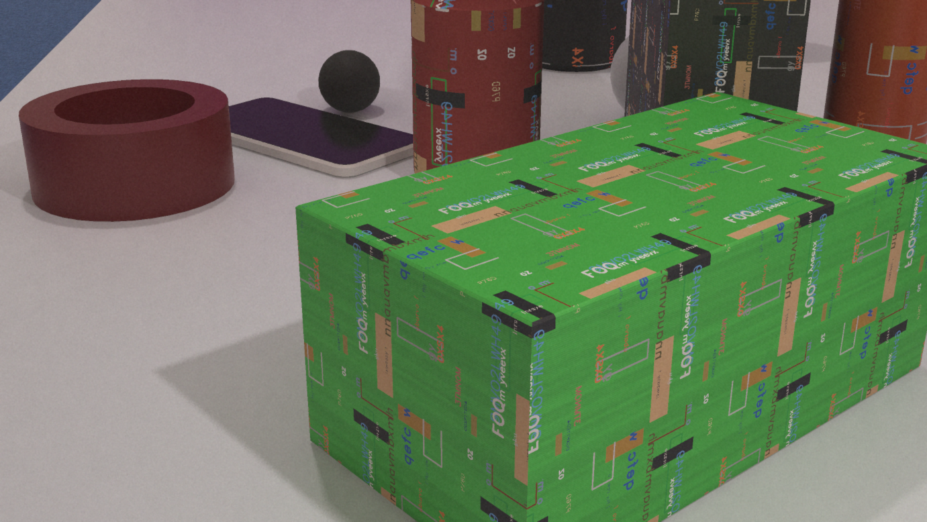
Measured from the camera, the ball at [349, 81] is 0.76m away.
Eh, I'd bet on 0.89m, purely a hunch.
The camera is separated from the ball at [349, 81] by 0.76m.
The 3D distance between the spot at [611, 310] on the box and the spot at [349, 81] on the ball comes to 0.49m.
